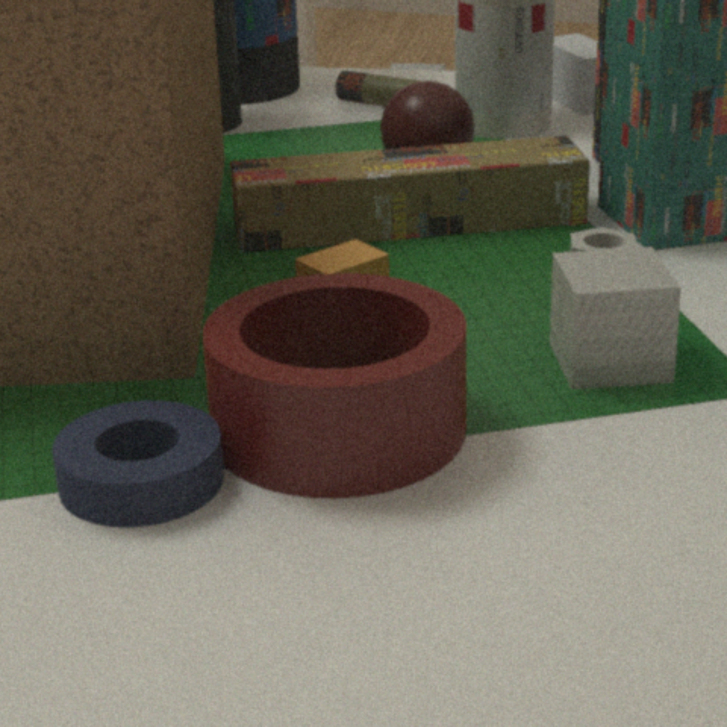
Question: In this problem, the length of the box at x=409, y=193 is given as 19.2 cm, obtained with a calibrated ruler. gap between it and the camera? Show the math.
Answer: True size: about 19.2 cm (from the question)
Opposite edges: (233, 207), (588, 179)
Size in pixels = sqrt((588 - 233)^2 + (207 - 179)^2) = 356 px
Focal length: about 1440 px
Distance = focal length * true size / size in pixels = 1440 * 19.2 / 356 = 77.7 cm
